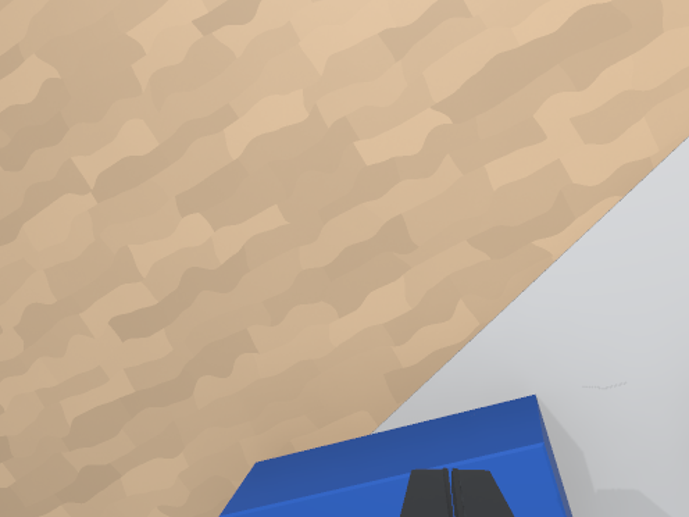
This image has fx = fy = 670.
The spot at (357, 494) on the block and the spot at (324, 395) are 42 millimetres apart.
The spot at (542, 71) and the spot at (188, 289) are 132 millimetres apart.
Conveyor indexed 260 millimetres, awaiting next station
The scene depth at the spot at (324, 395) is 225 millimetres.
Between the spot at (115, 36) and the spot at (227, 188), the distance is 58 millimetres.
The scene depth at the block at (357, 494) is 190 millimetres.
